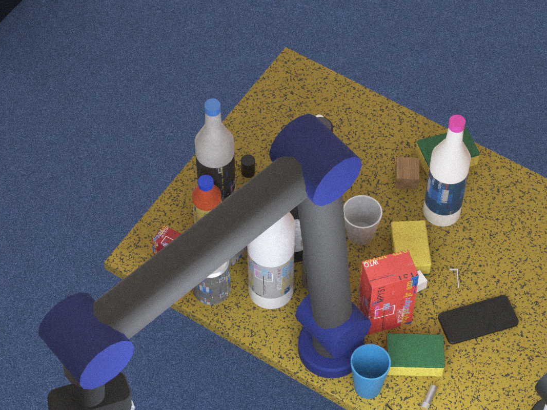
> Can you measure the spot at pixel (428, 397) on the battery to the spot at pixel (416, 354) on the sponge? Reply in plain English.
Between the spot at pixel (428, 397) on the battery and the spot at pixel (416, 354) on the sponge, the distance is 0.08 metres.
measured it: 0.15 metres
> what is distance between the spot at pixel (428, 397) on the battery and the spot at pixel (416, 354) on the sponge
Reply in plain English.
The segment joining the spot at pixel (428, 397) on the battery and the spot at pixel (416, 354) on the sponge has a length of 0.15 metres.
